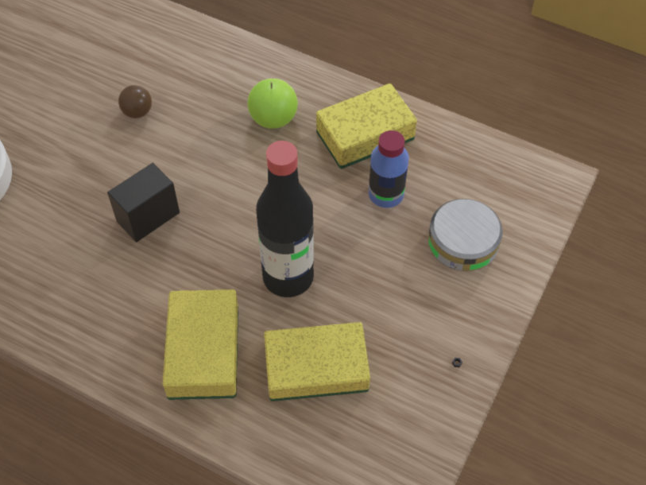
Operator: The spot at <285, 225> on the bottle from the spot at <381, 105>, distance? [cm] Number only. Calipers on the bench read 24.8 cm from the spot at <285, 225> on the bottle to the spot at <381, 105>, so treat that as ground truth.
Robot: 24.8
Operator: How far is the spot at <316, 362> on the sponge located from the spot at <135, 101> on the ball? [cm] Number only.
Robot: 35.8
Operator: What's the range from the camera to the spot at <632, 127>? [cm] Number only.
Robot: 185.2
